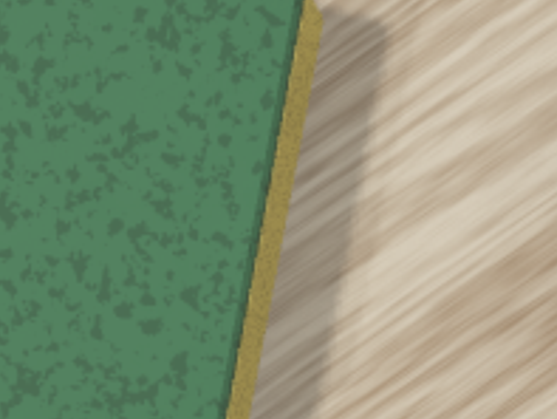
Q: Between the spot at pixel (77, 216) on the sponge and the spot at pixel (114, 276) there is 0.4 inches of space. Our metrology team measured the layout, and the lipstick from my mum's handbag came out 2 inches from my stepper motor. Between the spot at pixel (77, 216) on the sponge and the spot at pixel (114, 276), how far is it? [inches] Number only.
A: 0.4
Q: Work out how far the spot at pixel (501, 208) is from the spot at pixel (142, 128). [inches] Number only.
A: 2.6
